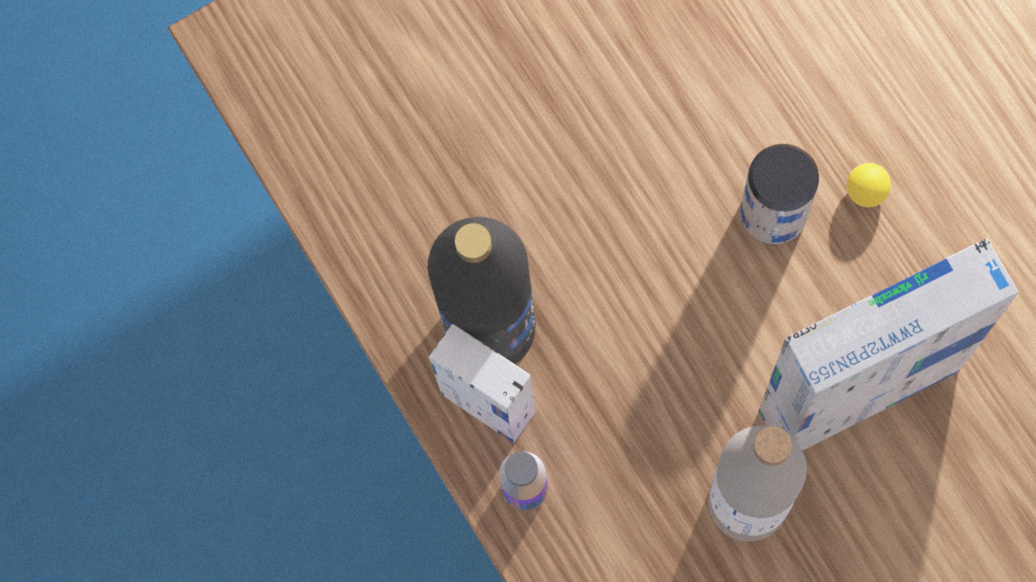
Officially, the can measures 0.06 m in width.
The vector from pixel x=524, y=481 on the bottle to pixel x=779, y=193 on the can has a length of 0.34 m.
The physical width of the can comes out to 0.06 m.
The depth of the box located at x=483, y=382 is 1.81 m.
